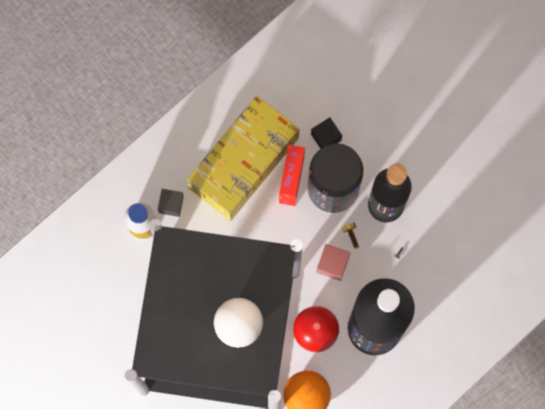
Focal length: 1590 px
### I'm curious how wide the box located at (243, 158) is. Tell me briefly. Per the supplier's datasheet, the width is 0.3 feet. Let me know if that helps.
0.3 feet

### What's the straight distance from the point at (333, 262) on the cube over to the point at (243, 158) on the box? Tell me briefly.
Straight line: 0.7 feet.

